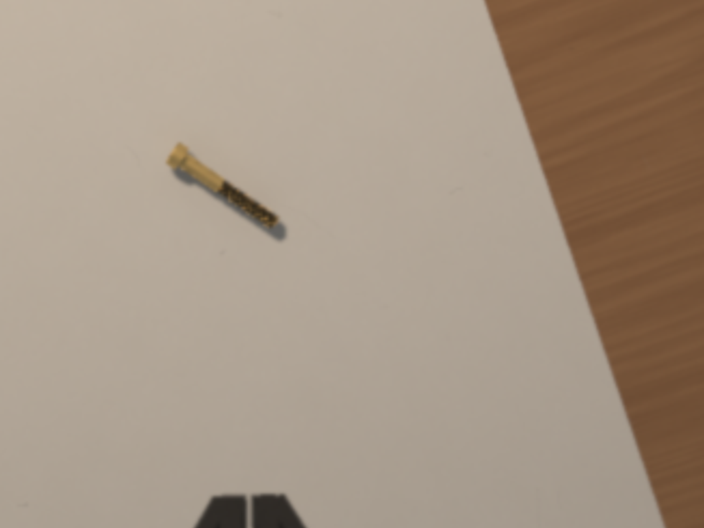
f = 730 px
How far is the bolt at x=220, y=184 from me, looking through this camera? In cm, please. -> 21.4
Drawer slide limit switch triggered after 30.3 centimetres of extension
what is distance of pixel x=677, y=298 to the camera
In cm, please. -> 25.6
